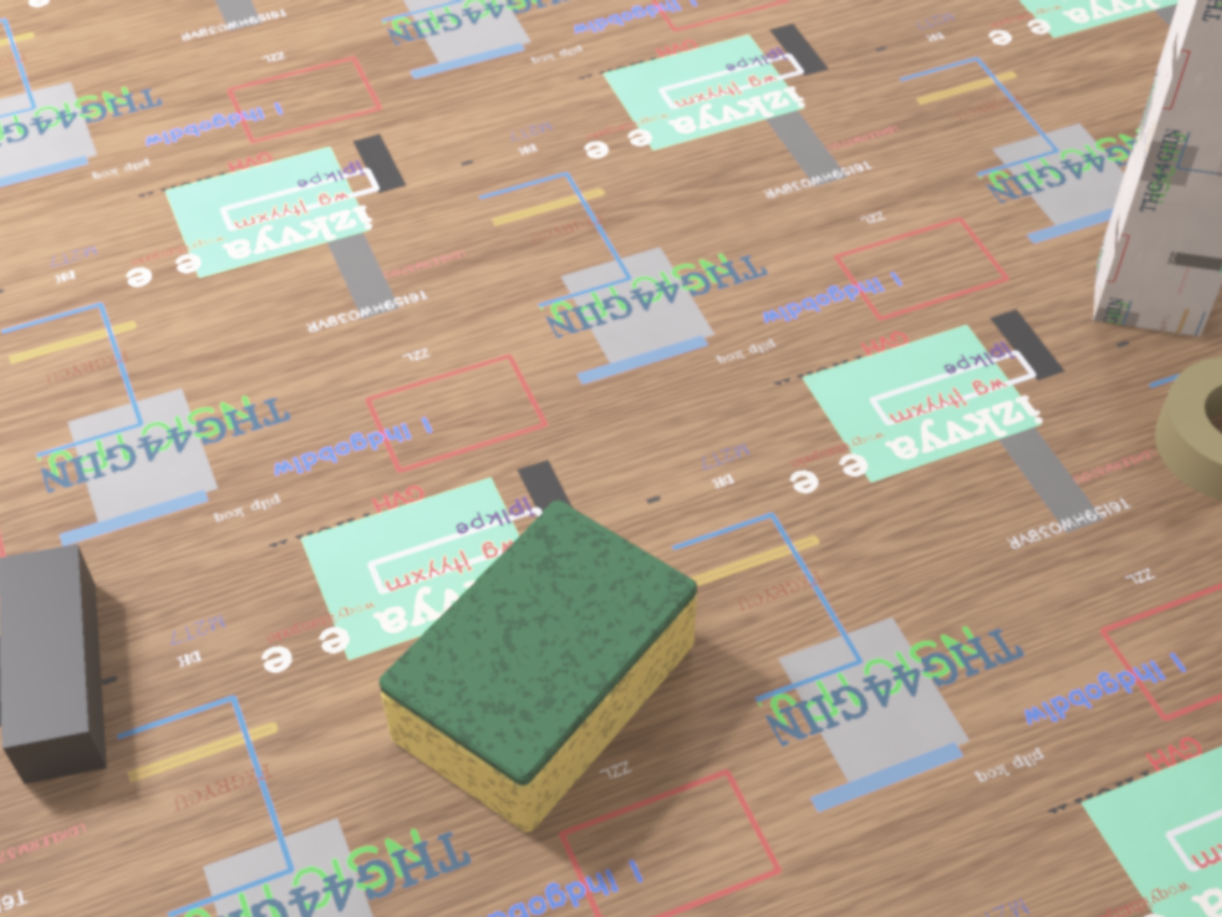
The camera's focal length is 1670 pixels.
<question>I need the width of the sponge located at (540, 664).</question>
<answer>7 centimetres</answer>
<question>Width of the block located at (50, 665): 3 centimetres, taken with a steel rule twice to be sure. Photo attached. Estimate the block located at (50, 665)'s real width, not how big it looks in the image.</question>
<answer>3 centimetres</answer>
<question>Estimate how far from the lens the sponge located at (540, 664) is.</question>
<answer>52 centimetres</answer>
